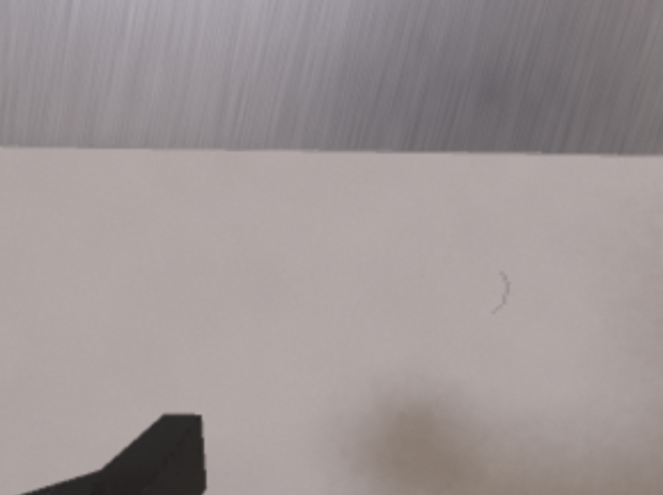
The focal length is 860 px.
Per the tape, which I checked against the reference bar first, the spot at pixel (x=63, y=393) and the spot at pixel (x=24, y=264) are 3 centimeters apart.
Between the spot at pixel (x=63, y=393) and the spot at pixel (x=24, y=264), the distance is 3 centimeters.
